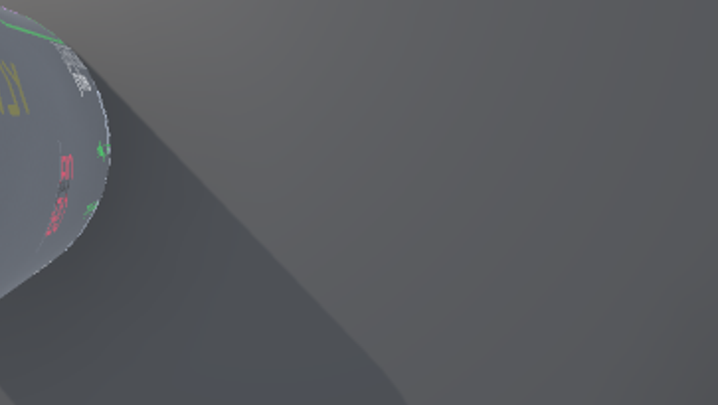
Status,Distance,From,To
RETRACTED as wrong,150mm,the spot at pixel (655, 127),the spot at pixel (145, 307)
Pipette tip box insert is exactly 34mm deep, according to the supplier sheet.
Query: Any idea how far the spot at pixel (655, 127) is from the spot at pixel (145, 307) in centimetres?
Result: 12.6 cm.
